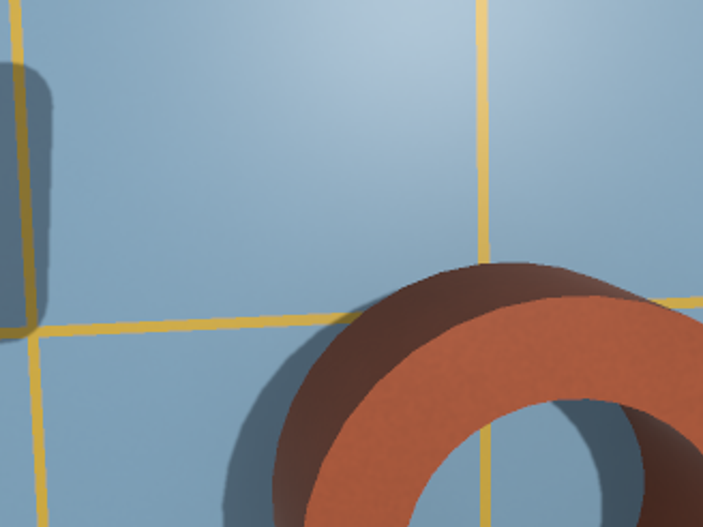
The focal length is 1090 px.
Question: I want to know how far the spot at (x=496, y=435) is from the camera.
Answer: The depth is 5 inches.

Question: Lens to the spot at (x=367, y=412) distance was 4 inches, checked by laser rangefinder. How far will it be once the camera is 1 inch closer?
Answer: It works out to 3 inches.

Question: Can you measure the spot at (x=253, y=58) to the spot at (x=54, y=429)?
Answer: It comes to 2 inches.

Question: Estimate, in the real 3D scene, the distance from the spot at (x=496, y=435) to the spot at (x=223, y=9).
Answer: It comes to 2 inches.

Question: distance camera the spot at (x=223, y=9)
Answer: The depth is 4 inches.

